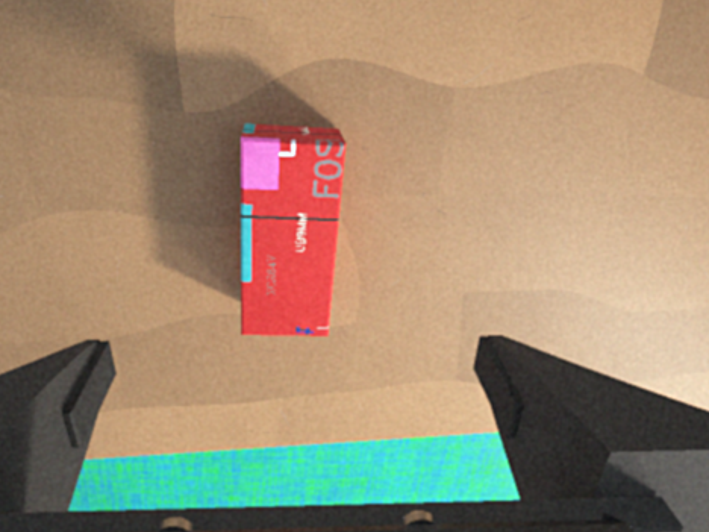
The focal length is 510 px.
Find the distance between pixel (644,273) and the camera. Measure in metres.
0.2

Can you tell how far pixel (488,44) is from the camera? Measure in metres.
0.153

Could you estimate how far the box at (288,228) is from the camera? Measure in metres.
0.149

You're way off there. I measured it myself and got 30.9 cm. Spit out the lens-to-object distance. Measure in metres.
0.309

